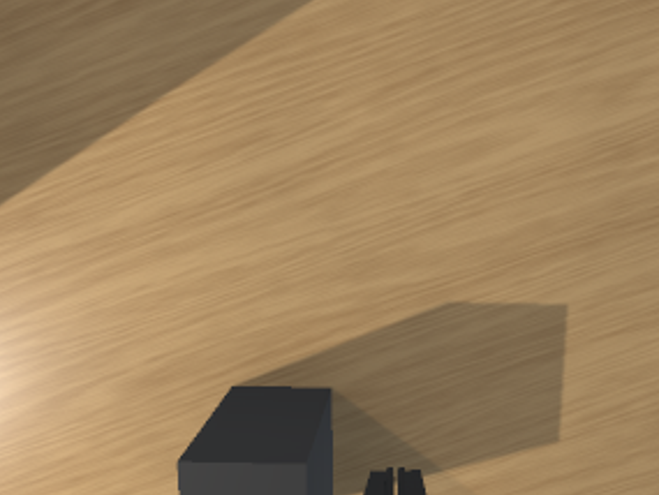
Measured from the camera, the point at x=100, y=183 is 22.1 cm away.
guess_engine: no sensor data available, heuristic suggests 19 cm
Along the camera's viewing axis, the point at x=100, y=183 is 22.1 cm out.
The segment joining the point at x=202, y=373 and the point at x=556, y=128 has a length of 14.7 cm.
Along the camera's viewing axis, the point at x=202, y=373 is 22.9 cm out.
